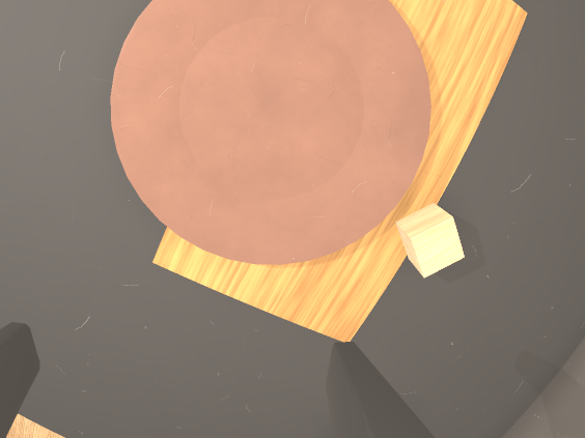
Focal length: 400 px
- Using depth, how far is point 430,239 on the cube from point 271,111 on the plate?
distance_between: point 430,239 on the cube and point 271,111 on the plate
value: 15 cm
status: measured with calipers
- 15 cm
